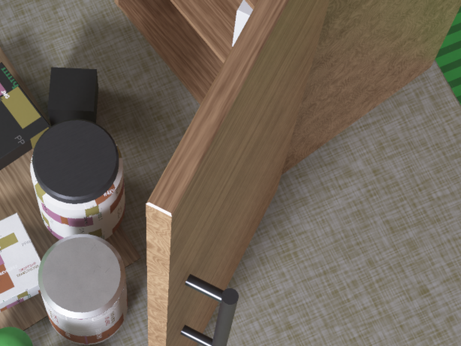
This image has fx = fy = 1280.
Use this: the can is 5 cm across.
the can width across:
5 cm.
